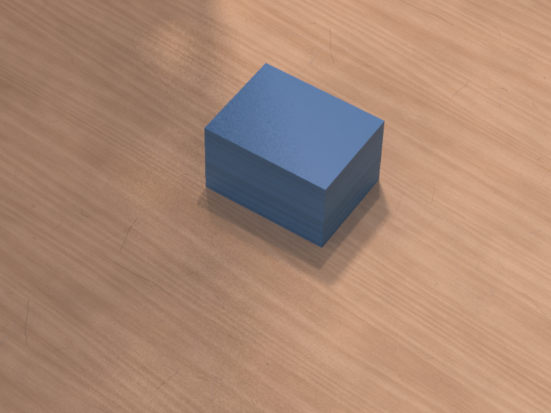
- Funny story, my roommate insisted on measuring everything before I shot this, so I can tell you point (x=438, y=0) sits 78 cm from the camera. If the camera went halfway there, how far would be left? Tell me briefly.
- Going by the figure you gave, it's 39 cm.
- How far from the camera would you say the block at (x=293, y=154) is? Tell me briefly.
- The depth of the block at (x=293, y=154) is 67.2 cm.
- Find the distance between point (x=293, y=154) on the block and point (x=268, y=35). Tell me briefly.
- The 3D distance between point (x=293, y=154) on the block and point (x=268, y=35) comes to 10.7 cm.
